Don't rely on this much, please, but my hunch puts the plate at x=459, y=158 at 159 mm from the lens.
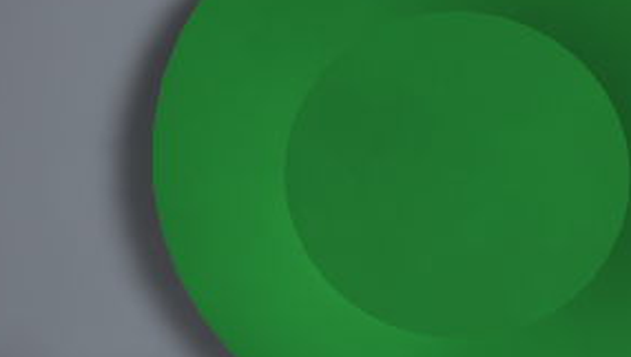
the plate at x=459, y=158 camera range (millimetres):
214
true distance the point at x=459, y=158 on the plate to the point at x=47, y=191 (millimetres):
150
